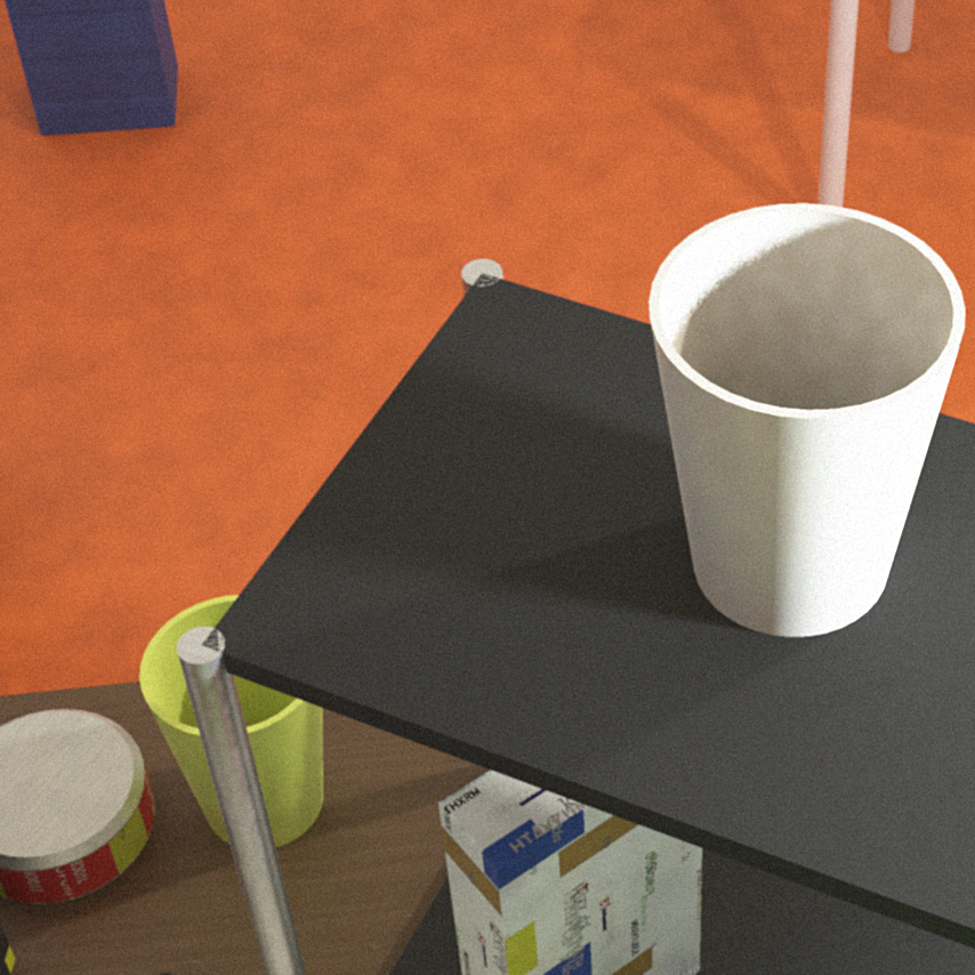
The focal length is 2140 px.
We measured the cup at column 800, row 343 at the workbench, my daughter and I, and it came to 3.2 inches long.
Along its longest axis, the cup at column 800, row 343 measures 3.2 inches.
